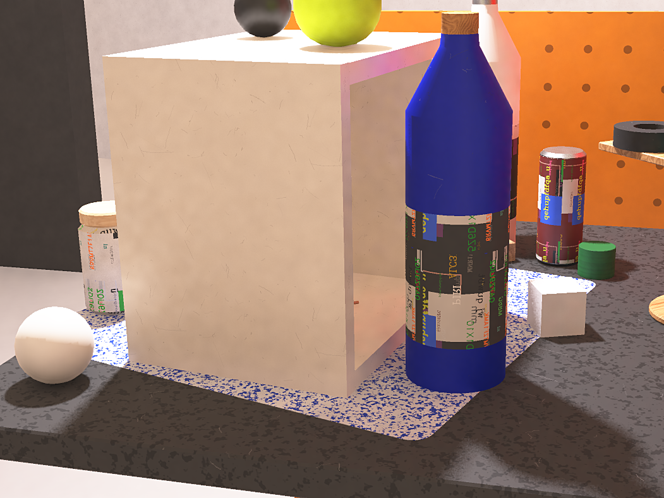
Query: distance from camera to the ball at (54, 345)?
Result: 85.9 centimeters
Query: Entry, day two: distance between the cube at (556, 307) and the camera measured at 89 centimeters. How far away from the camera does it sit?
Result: 89 centimeters
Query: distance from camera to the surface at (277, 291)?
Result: 78.7 centimeters
